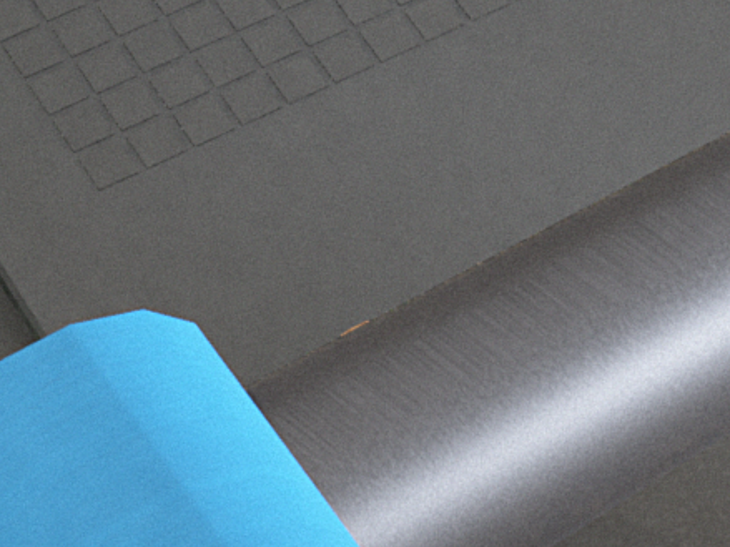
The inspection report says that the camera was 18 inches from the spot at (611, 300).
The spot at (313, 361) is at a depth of 17.2 inches.
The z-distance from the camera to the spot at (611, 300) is 18 inches.
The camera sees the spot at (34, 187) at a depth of 36.4 inches.
